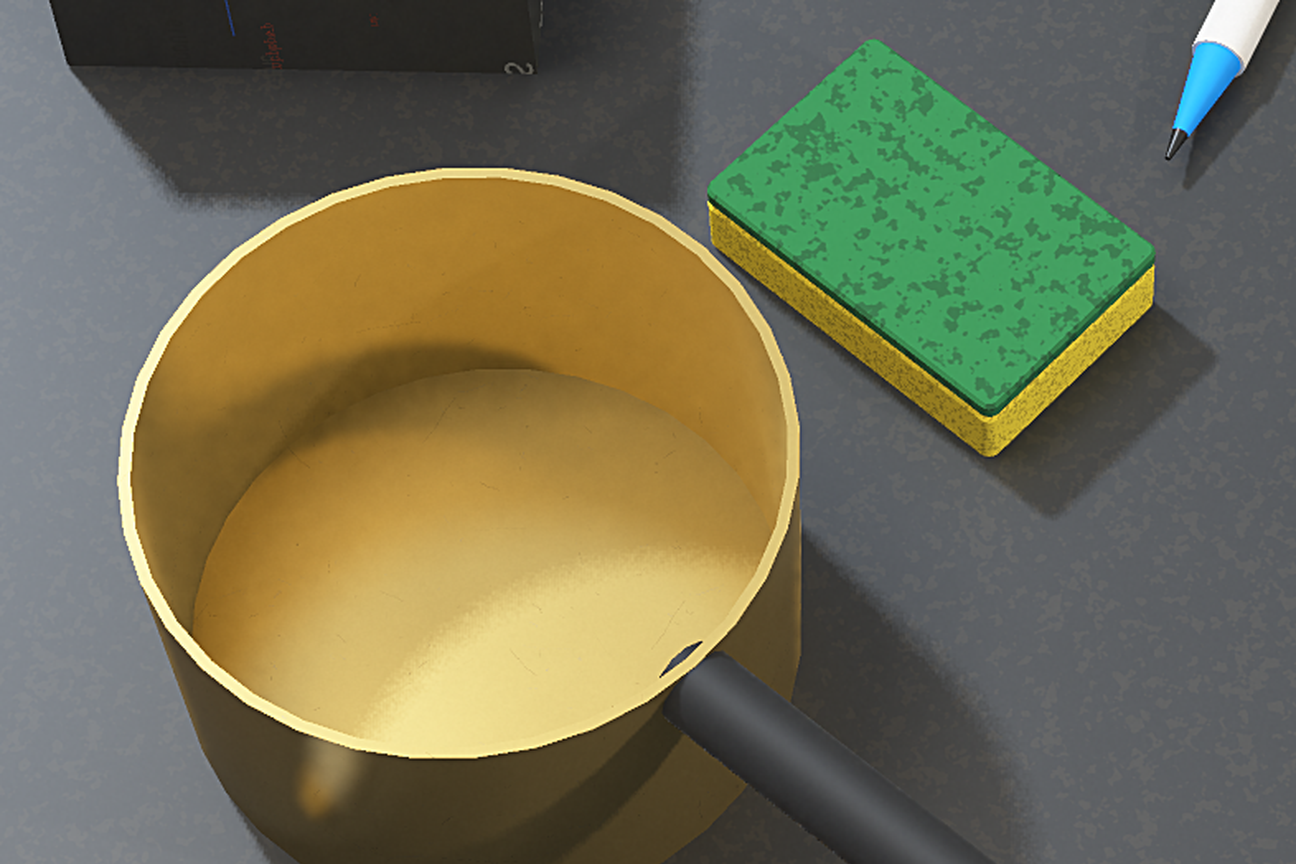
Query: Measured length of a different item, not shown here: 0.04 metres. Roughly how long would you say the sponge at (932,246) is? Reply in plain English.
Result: It's about 0.11 metres long.
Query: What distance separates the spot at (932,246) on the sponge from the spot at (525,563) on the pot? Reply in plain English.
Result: Somewhere around 0.14 metres.
